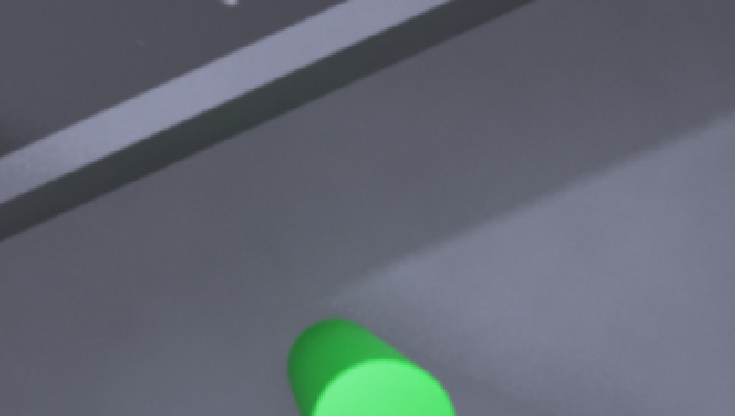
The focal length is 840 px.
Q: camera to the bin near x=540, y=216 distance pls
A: The depth of the bin near x=540, y=216 is 22 centimetres.
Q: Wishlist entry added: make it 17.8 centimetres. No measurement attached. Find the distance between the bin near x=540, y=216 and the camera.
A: The depth of the bin near x=540, y=216 is 22 centimetres.
